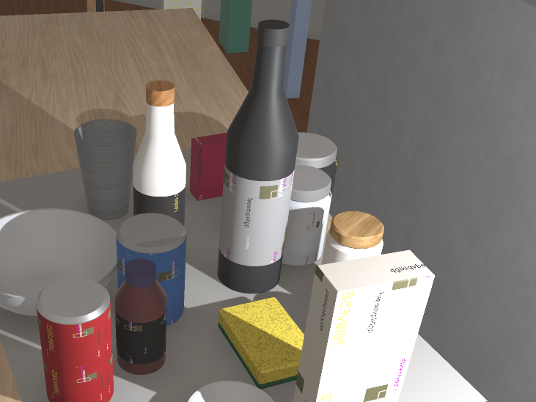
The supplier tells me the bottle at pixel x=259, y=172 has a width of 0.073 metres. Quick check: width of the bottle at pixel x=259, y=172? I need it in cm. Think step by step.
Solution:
Actual size ≈ 7.3 cm (as stated)
So the width is 7.3 cm.
